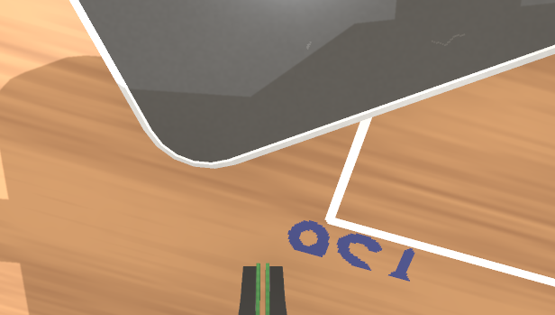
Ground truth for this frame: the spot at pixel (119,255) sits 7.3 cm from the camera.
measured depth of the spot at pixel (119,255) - 7.3 cm
